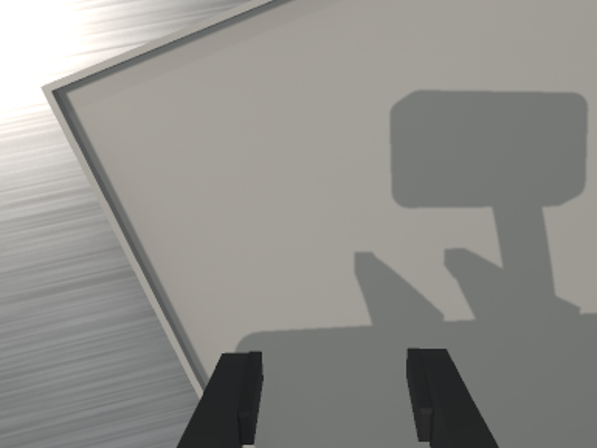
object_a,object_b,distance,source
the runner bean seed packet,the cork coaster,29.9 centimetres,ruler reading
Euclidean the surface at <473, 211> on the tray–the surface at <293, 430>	9.6 centimetres
